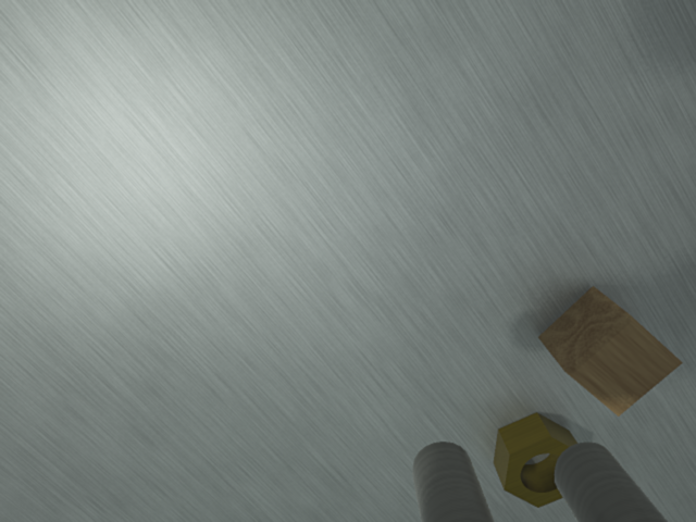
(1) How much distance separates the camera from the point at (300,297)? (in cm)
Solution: 16.1
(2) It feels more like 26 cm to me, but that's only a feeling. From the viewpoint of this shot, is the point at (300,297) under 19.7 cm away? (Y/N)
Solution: Y.
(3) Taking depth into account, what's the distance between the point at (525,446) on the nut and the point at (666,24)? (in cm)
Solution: 13.2
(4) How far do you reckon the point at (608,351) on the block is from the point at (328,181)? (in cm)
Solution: 9.4
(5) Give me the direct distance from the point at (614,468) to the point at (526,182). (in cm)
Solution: 8.5
